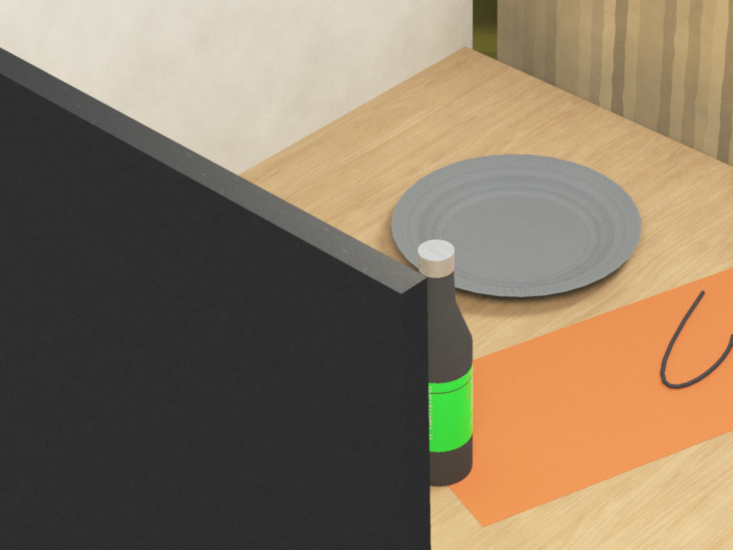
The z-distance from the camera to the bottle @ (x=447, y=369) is 1.85 metres.
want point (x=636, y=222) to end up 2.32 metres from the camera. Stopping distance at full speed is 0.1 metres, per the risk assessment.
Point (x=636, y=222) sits 2.2 metres from the camera.
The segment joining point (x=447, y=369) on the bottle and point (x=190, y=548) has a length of 0.44 metres.
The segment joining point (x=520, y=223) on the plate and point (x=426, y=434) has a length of 1.01 metres.
